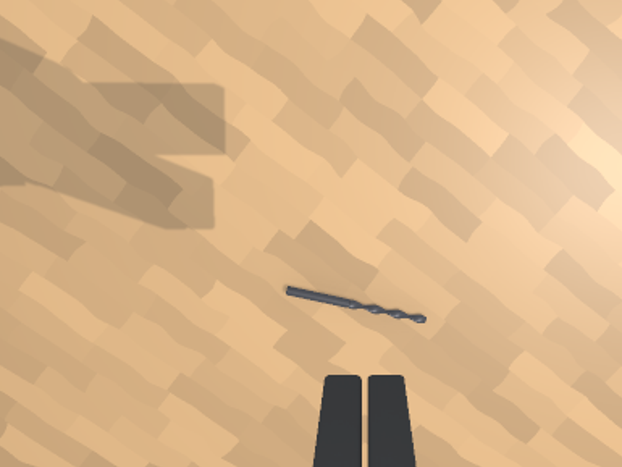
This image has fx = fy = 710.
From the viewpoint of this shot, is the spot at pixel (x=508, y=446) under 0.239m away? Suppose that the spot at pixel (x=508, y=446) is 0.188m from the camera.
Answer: yes
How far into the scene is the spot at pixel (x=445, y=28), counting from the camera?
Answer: 0.161m
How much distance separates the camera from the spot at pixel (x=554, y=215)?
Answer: 0.171m
